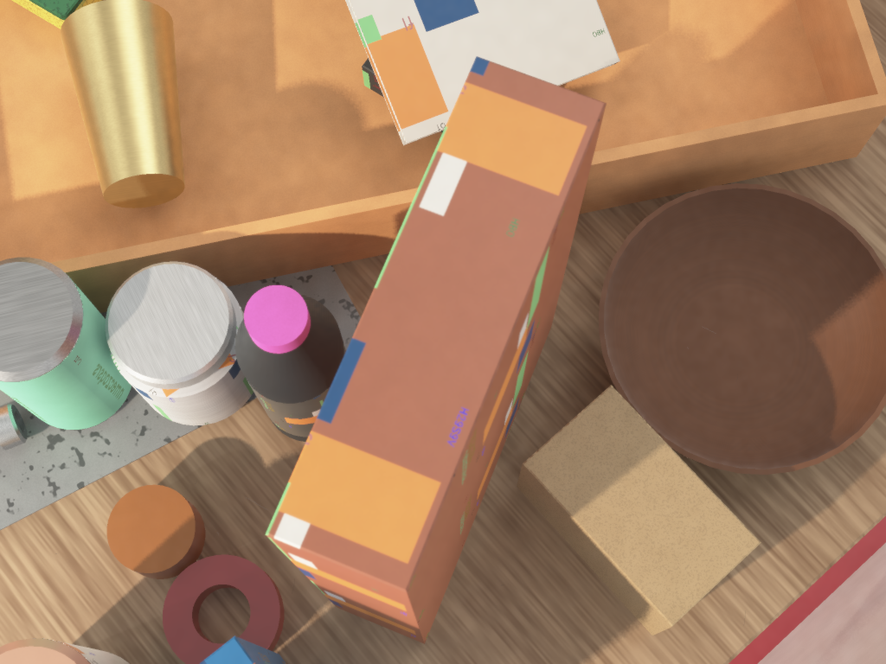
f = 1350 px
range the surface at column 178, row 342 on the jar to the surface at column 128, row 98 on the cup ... 16.3 cm.
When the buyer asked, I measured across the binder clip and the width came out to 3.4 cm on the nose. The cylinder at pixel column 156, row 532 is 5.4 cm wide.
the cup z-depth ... 76.8 cm.
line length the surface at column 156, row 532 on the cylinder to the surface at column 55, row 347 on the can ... 12.5 cm.
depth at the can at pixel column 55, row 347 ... 66.7 cm.
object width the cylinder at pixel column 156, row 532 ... 5.4 cm.
